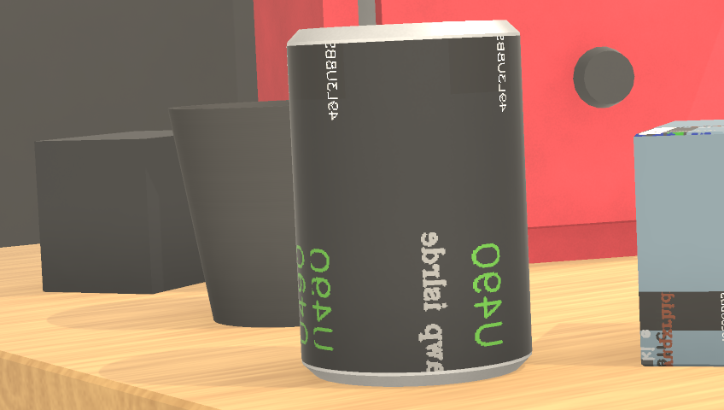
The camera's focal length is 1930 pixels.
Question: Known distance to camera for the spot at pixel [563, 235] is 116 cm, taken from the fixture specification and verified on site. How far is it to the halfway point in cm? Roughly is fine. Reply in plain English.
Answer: That comes to 58 cm.

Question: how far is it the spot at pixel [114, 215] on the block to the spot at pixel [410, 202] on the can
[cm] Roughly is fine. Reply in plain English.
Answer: It comes to 39 cm.

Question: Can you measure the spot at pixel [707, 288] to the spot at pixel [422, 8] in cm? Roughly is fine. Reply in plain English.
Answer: I get 39 cm.

